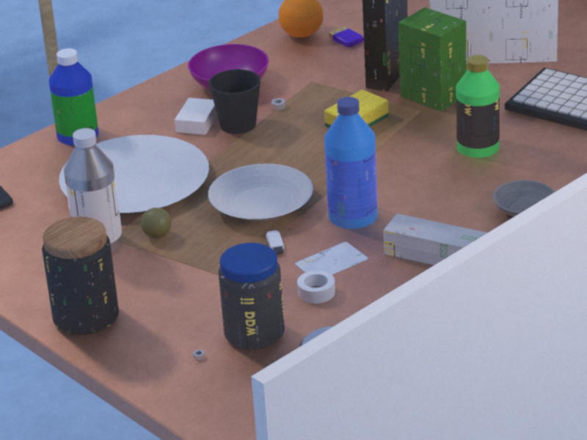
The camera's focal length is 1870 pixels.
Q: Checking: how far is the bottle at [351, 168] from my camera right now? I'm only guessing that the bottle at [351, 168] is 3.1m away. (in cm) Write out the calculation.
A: Real span: about 6.8 cm
Endpoints: (326, 163), (375, 161)
Span in the image = sqrt((375 - 326)^2 + (163 - 161)^2) = 49 px
Distance from the camera = focal length * real span / span in the image = 1870 * 6.8 / 49 = 259.5 cm
